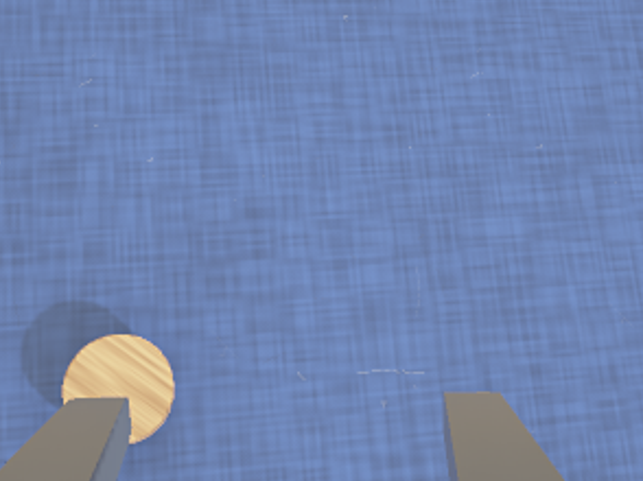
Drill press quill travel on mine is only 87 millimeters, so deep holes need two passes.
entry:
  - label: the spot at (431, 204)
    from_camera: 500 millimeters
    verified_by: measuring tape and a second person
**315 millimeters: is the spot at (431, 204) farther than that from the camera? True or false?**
True.

